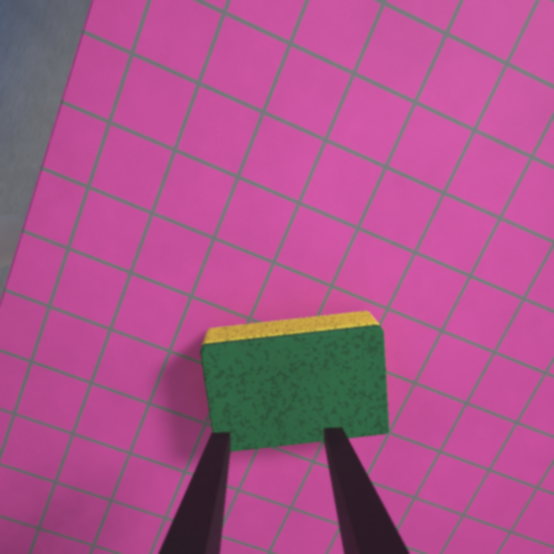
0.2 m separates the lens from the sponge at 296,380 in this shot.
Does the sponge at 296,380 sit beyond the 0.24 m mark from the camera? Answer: nope
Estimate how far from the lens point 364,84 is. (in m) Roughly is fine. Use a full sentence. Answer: The depth of point 364,84 is 0.2 m.
